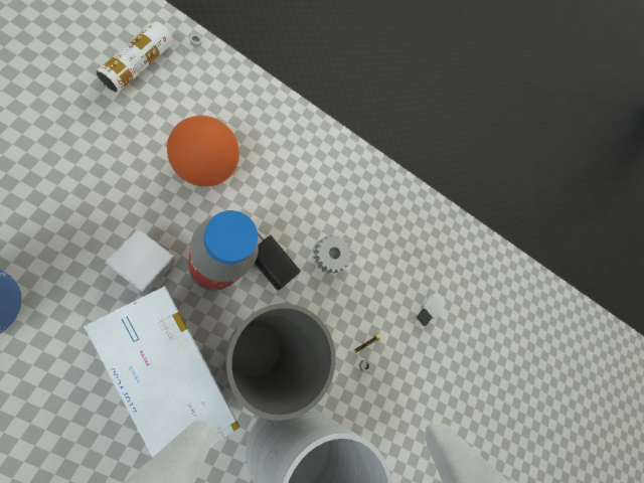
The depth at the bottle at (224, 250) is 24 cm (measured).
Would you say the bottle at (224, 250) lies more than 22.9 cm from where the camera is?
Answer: yes
